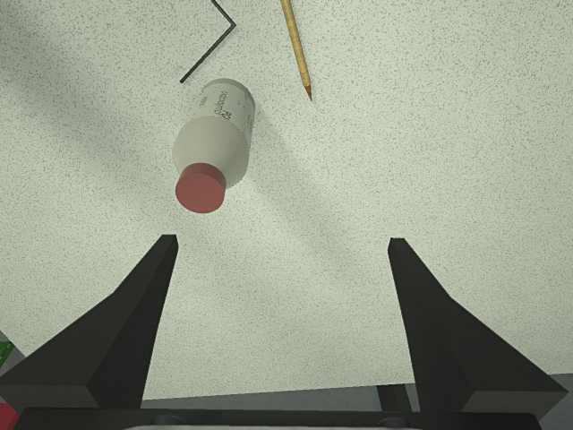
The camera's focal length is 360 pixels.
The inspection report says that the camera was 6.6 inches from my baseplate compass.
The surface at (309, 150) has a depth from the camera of 14 inches.
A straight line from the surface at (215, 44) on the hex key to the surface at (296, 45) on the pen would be 3 inches long.
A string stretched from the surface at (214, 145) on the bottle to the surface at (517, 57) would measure 11 inches.
